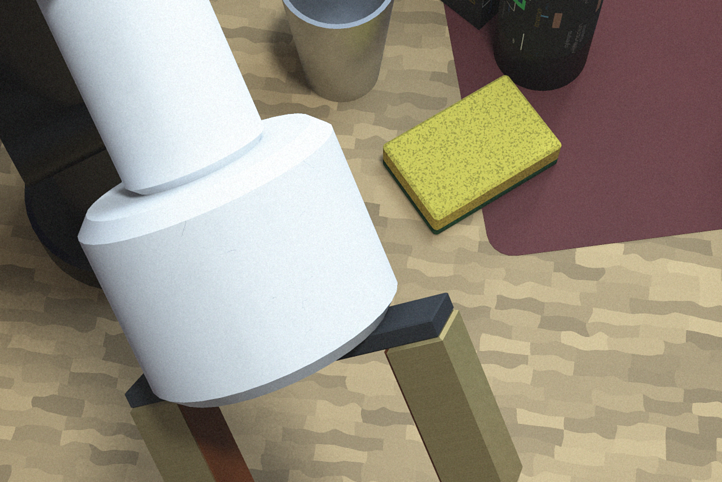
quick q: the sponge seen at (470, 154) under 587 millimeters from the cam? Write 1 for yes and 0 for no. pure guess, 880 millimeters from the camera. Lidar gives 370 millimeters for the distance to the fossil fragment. 0.
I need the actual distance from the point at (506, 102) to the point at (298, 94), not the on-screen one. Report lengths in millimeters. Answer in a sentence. Measured in 3D, the distance from the point at (506, 102) to the point at (298, 94) is 132 millimeters.
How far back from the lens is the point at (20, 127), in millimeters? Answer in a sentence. The depth of the point at (20, 127) is 620 millimeters.
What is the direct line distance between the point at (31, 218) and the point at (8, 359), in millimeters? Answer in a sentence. As the crow flies, the point at (31, 218) to the point at (8, 359) is 83 millimeters.
